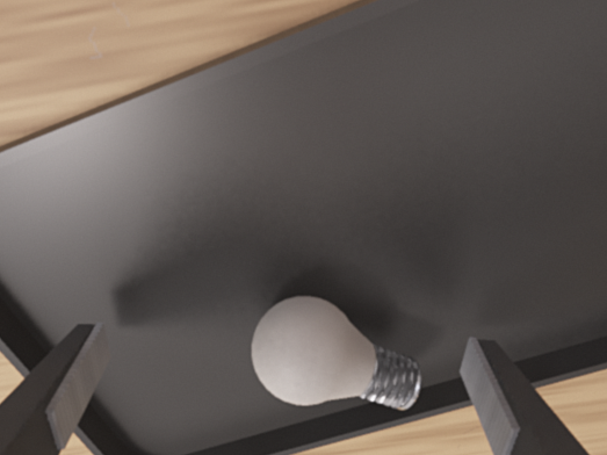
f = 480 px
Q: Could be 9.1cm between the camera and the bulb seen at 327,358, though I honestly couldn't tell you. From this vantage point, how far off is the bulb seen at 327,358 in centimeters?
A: 10.7cm
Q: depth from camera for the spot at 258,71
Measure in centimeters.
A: 9.9cm
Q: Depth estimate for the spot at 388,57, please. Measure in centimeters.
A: 10cm
